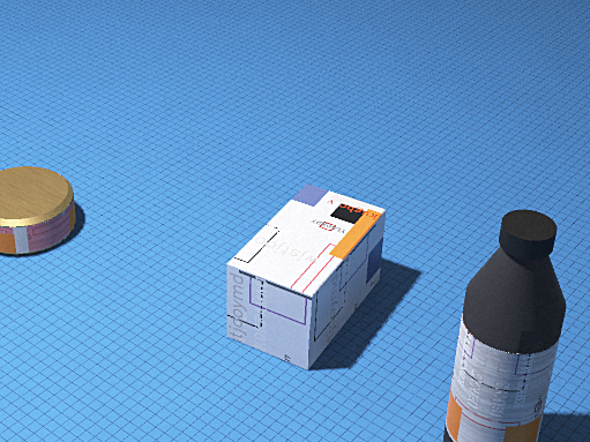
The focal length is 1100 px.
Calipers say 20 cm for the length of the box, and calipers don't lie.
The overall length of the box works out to 20 cm.
